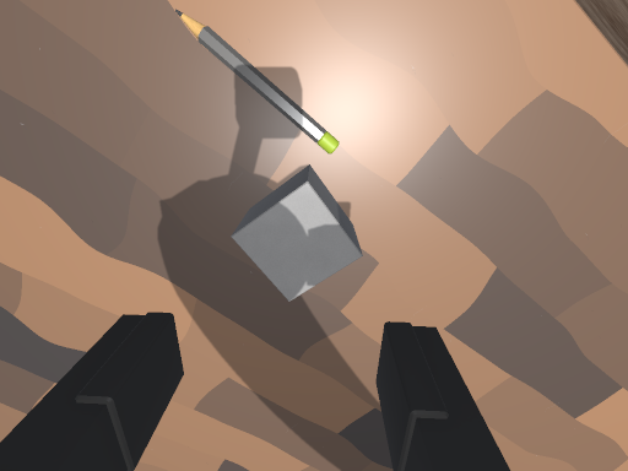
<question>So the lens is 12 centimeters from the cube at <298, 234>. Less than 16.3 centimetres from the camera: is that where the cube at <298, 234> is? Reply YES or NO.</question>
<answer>YES</answer>
